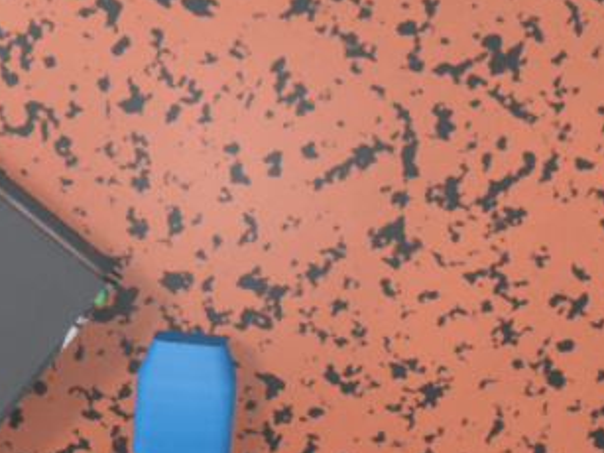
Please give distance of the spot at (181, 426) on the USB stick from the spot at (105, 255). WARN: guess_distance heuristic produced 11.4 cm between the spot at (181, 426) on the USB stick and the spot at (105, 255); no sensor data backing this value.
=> Around 2.9 cm
